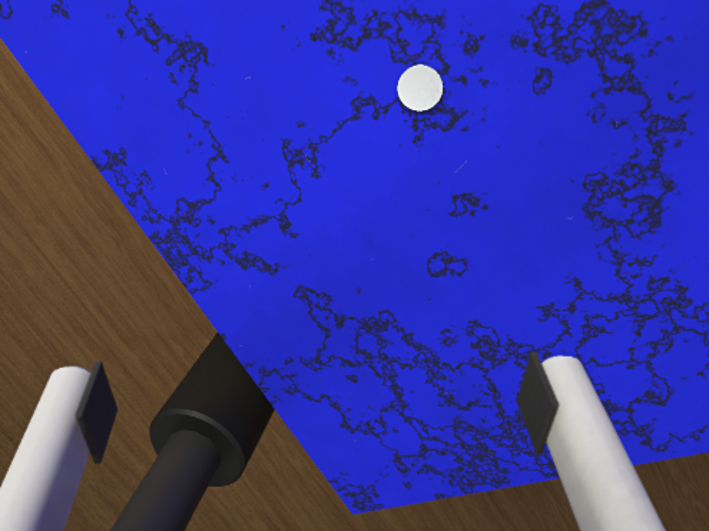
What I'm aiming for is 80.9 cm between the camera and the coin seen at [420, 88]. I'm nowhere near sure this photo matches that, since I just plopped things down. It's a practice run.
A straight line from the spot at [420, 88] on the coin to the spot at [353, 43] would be 4.4 cm long.
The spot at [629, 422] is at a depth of 40.1 cm.
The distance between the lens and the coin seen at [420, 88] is 32.3 cm.
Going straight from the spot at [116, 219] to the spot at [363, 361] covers 97.5 cm.
